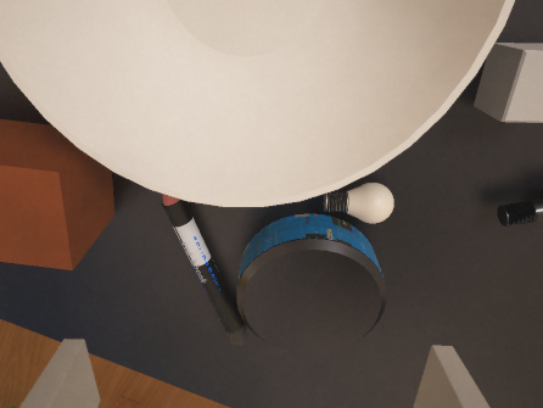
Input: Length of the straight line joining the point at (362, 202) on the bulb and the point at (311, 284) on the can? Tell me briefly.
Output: It comes to 5.2 cm.
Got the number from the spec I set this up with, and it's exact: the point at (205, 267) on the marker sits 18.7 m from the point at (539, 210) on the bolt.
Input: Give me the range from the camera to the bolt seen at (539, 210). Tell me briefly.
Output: The bolt seen at (539, 210) sits about 20.9 cm away.
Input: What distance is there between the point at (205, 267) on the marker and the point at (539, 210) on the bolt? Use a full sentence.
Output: Roughly 18.7 cm. The 18.7 m figure must have the wrong number or unit.
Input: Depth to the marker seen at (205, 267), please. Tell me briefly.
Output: Around 23.7 cm.
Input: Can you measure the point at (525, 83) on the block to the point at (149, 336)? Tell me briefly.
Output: ~27.3 cm
